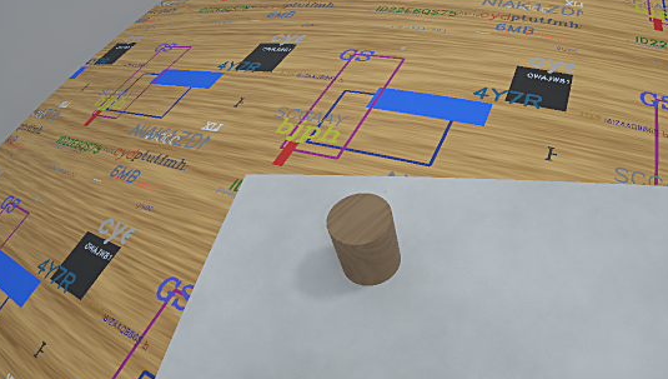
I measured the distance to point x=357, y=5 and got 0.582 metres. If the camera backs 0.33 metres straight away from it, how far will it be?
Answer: 0.912 metres
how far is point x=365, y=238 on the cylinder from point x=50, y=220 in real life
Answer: about 0.345 metres
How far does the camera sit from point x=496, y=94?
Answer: about 0.405 metres
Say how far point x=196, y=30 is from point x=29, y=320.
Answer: about 0.46 metres
